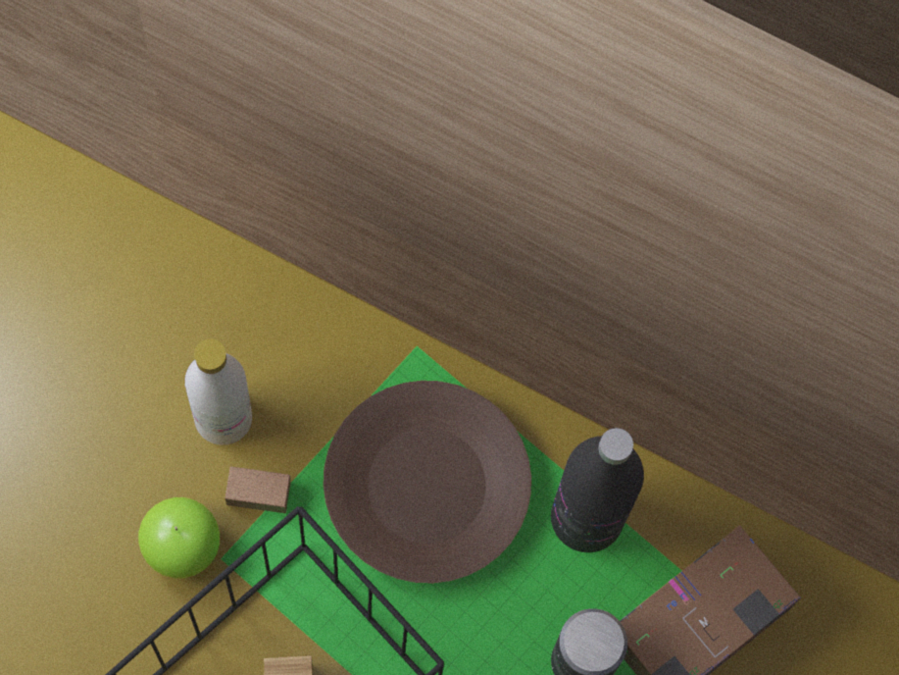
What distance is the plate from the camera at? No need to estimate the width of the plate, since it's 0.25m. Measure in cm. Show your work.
Real span ≈ 25.0 cm (given)
Endpoints: (324, 481), (530, 481)
Apparent span = 530 - 324 = 206 px
Focal length ≈ 2450 px
Distance = focal length × real span / apparent span = 2450 × 25.0 / 206 = 297.3 cm
